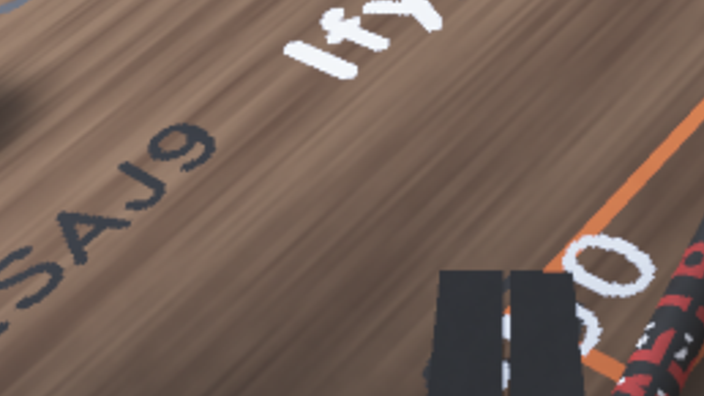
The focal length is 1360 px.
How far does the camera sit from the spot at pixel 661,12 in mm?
267
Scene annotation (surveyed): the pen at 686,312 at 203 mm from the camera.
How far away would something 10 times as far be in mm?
2030
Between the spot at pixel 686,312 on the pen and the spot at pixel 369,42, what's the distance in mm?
108
